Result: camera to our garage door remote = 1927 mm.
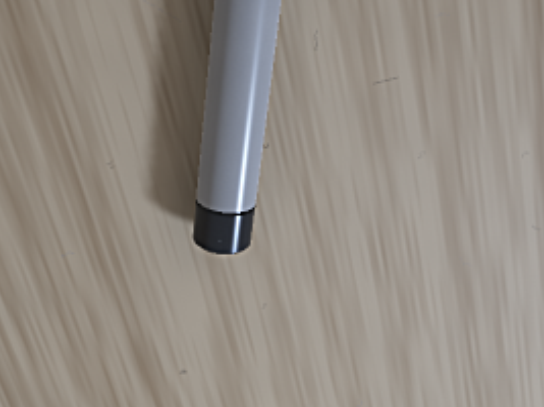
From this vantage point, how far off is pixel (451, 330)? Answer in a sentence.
The camera sees pixel (451, 330) at a depth of 265 mm.

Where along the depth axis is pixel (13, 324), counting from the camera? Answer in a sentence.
The camera sees pixel (13, 324) at a depth of 245 mm.

